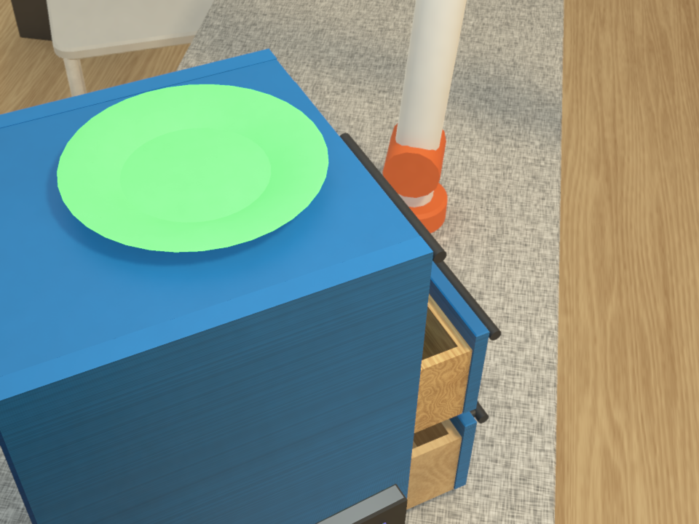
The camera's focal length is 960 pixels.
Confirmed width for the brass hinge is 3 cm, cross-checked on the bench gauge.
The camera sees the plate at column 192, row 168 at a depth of 64.2 cm.
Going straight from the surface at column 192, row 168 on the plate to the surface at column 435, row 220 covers 52.9 cm.
